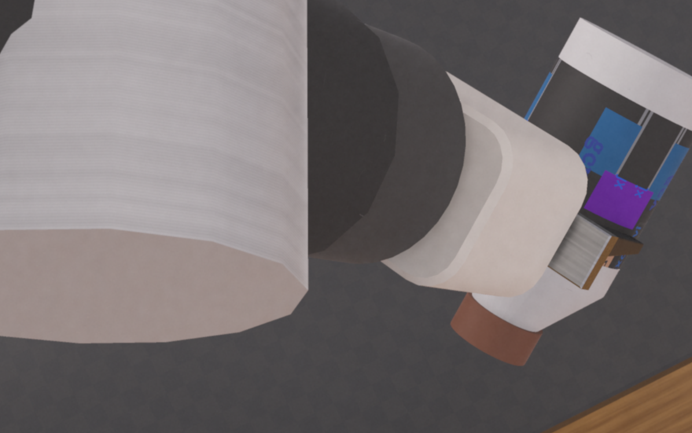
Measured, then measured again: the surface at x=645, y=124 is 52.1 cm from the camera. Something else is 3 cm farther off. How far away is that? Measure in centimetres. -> 55.1
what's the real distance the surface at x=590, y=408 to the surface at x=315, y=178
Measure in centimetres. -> 48.2
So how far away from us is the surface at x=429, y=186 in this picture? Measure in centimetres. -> 41.7
